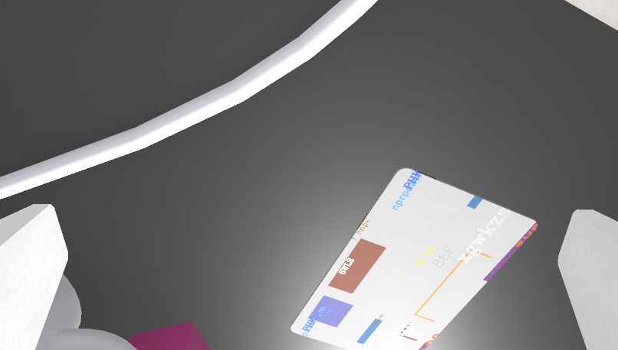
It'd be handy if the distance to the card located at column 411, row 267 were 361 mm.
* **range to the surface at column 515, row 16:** 145 mm.
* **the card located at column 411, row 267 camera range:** 196 mm.
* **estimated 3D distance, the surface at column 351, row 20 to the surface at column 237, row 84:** 35 mm.
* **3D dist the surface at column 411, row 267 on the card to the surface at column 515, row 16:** 92 mm.
